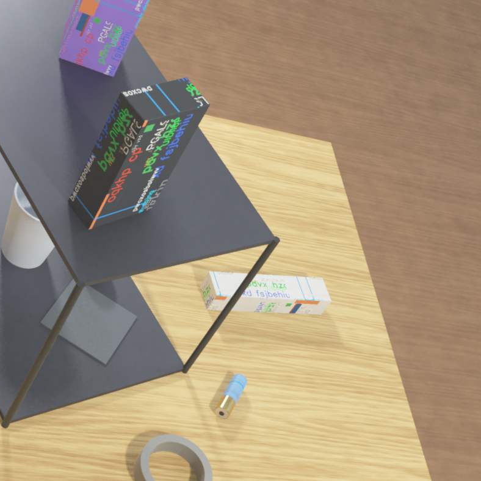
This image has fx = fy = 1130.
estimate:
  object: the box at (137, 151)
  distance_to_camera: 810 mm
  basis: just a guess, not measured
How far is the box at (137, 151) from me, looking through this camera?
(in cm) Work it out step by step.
Real span ≈ 18.9 cm
Edge pixels: (92, 228), (176, 79)
Span in the image = sqrt((176 - 92)^2 + (228 - 79)^2) = 171 px
Distance from the camera = focal length * real span / span in the image = 1130 * 18.9 / 171 = 124.9 cm
